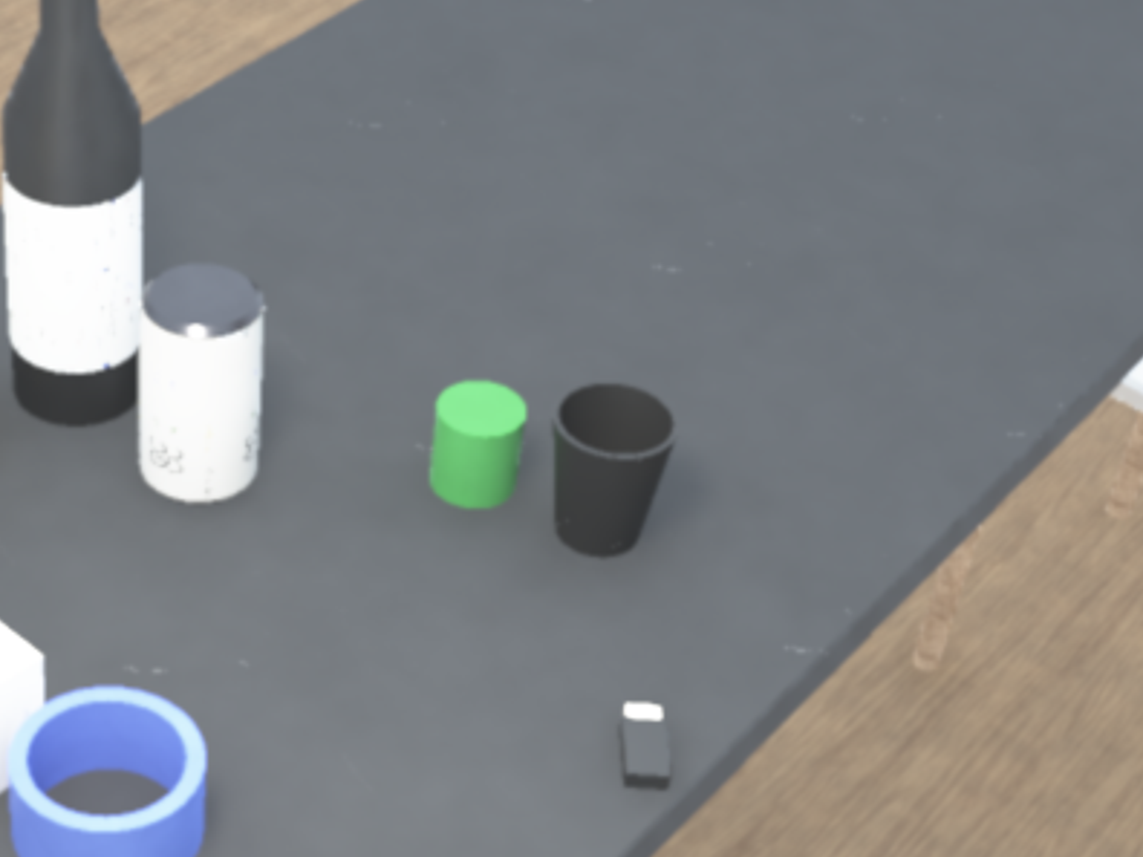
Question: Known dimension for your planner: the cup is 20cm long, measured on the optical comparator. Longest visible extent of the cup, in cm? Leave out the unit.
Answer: 20

